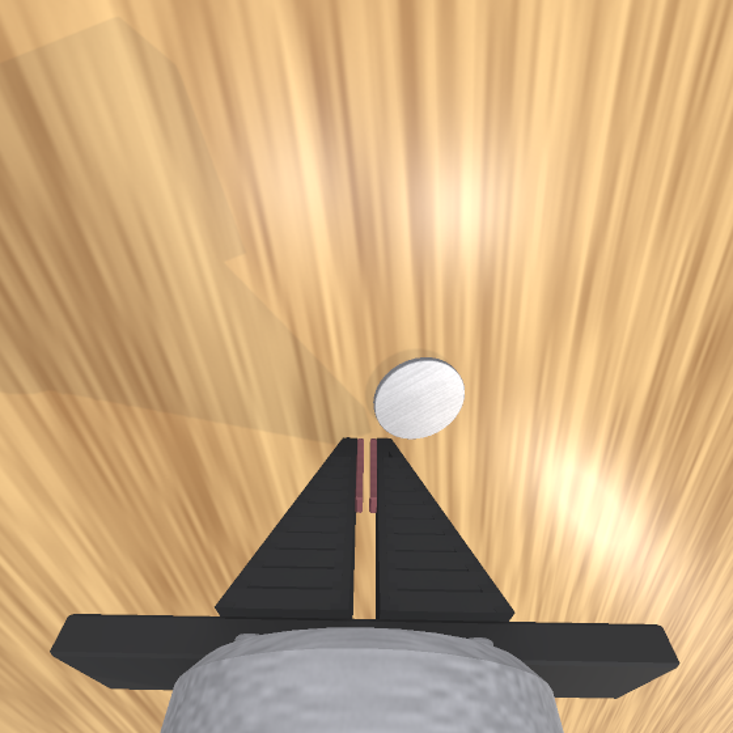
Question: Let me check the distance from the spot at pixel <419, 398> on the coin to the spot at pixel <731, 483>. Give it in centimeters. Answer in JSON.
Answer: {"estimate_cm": 14.4}

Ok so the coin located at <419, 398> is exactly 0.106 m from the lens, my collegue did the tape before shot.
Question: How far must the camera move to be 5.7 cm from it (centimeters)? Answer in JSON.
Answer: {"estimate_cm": 4.9}

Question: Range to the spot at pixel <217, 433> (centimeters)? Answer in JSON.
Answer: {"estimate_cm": 10.2}

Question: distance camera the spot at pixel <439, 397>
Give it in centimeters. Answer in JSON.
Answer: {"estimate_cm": 10.7}

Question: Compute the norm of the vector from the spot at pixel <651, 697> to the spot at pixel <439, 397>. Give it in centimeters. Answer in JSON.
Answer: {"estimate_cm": 30.1}

